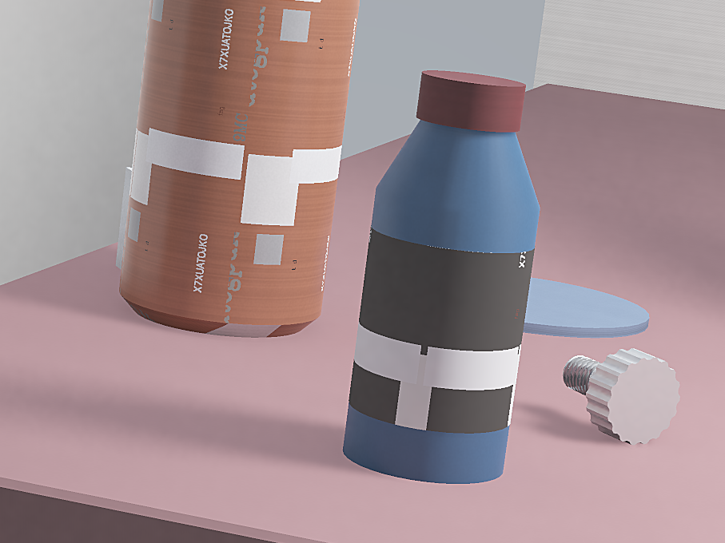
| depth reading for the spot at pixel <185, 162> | 78.3 cm |
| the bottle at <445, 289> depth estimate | 63.1 cm |
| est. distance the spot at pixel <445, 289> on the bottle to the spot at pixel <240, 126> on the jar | 16.9 cm |
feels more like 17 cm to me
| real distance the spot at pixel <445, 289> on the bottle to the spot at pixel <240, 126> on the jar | 16.9 cm |
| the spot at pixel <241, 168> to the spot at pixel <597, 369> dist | 14.9 cm |
